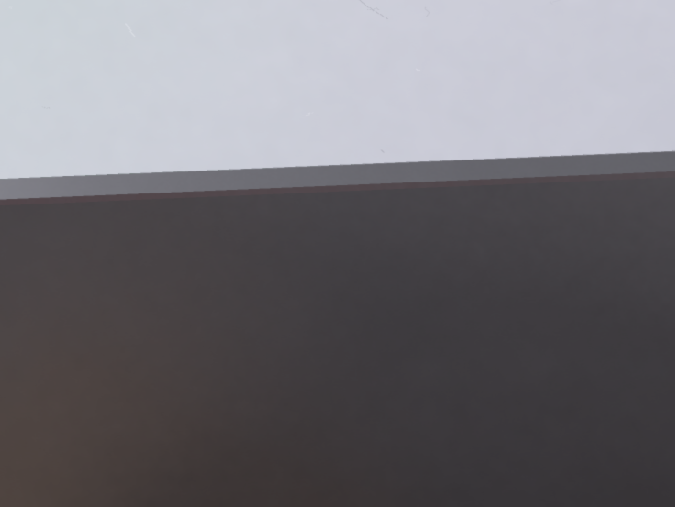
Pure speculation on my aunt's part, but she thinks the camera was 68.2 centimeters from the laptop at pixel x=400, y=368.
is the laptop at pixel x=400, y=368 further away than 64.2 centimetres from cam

No

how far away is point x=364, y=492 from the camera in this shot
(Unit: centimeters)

Approximately 58.5 centimetres

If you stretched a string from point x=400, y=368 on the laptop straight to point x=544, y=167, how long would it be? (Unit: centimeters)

Approximately 8.3 centimetres

